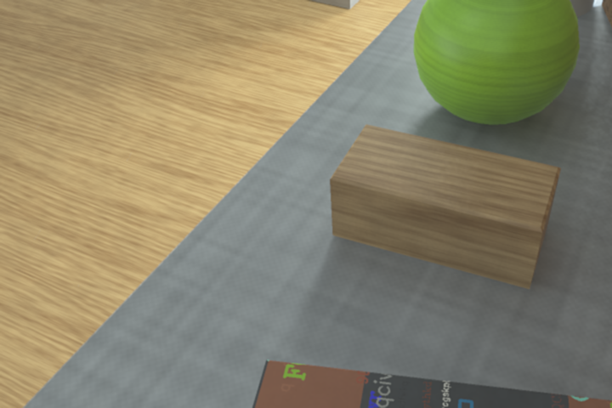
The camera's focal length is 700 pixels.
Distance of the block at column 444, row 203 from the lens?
20.5cm

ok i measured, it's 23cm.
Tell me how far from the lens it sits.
23cm

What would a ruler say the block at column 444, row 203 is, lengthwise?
7.3cm

